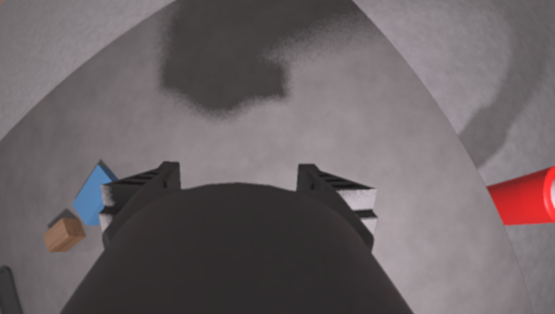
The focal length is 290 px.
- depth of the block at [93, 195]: 0.381 m.
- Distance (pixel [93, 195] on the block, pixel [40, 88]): 2.248 m.
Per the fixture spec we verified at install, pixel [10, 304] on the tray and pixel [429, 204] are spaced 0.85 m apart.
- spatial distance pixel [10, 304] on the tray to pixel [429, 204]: 0.85 m.
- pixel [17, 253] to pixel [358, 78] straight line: 0.753 m.
